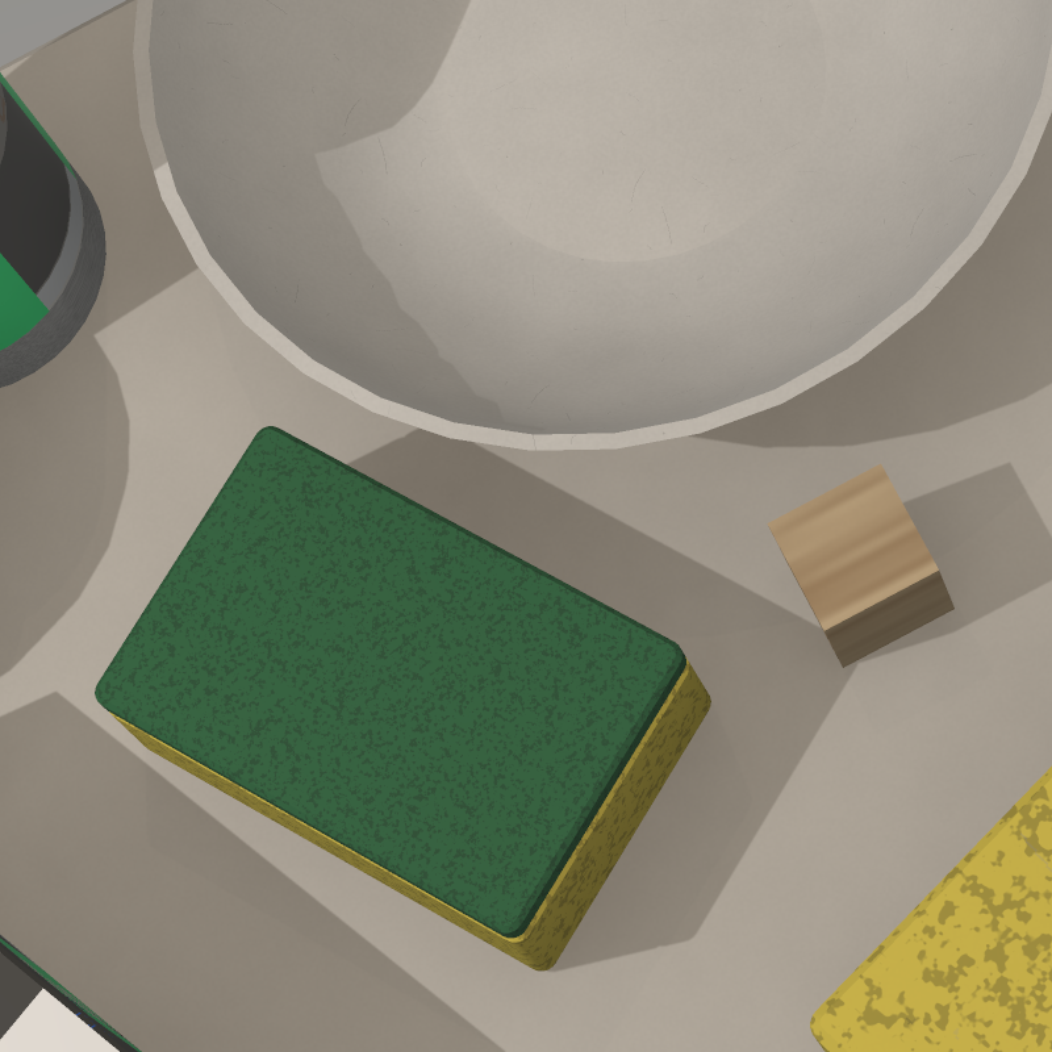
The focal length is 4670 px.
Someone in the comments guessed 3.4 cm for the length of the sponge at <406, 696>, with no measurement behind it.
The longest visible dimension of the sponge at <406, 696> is 9.6 cm.
